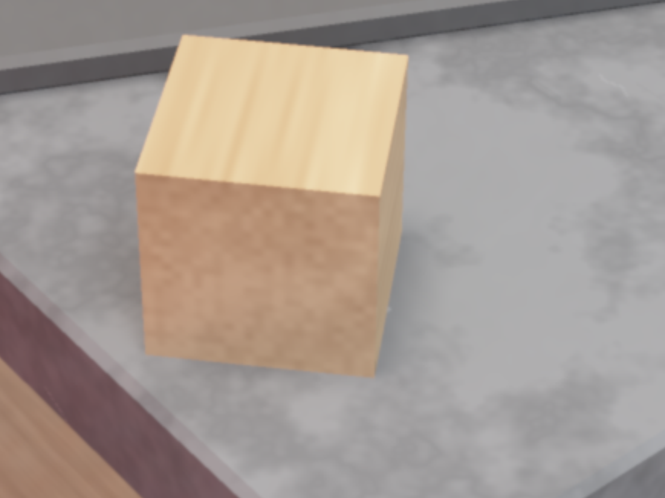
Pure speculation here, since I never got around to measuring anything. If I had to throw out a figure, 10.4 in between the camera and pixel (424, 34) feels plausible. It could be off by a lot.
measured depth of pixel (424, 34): 19.8 in.
